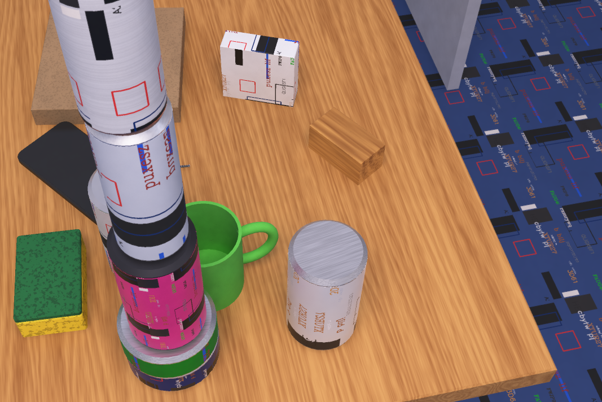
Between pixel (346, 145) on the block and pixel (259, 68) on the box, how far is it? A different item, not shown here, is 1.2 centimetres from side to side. 13.3 centimetres
